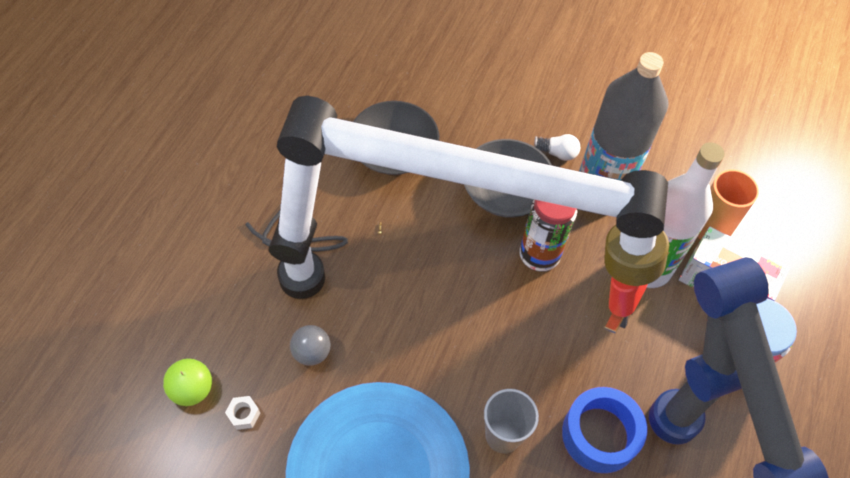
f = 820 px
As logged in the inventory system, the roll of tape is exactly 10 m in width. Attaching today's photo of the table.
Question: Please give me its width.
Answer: Roughly 10.3 centimetres. The 10 m figure must have the wrong number or unit.

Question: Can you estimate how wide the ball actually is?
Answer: 5.5 centimetres.

